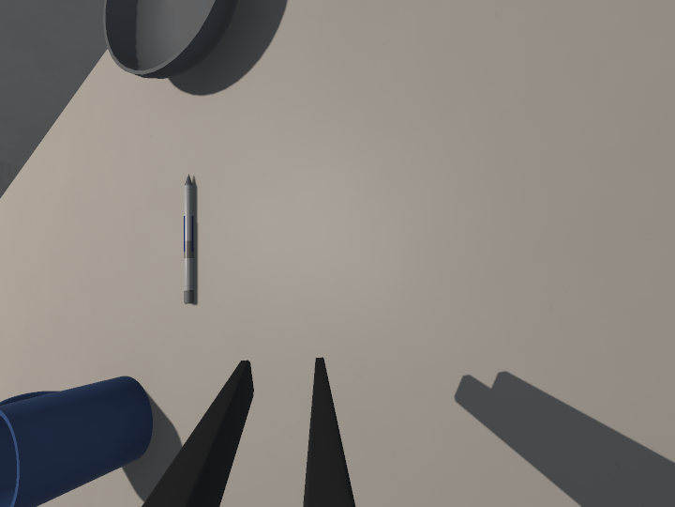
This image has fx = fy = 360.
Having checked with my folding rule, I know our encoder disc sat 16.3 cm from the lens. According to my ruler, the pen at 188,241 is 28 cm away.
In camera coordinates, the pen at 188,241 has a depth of 28 cm.
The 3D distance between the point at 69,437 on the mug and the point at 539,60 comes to 36.8 cm.
